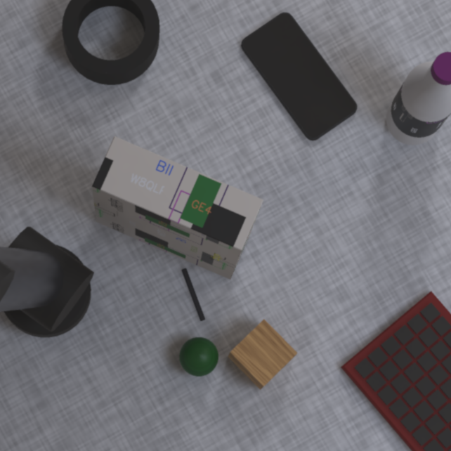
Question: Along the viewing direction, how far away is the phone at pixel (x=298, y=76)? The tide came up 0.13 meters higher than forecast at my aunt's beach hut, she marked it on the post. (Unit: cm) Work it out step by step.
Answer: True size ~ 14.0 cm
Opposite edges: (262, 26), (335, 126)
Size in pixels = sqrt((335 - 262)**2 + (126 - 26)**2) = 124 px
Focal length ~ 1770 px
Distance = focal length * true size / size in pixels = 1770 * 14.0 / 124 = 199.8 cm
